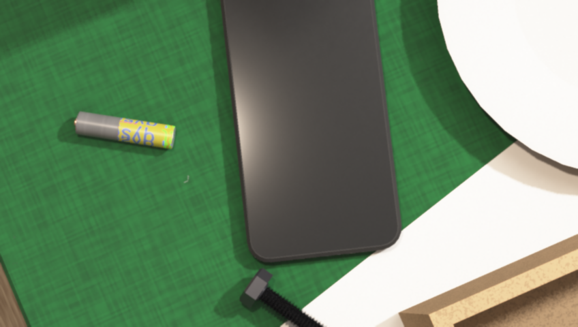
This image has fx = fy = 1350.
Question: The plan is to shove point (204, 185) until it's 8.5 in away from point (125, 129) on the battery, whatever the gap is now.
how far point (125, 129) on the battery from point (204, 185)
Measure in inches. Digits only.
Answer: 1.7

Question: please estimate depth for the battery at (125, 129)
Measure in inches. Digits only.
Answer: 23.8

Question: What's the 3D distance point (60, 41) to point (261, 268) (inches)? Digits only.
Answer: 5.5

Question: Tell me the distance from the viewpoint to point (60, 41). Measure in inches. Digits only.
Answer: 24.4

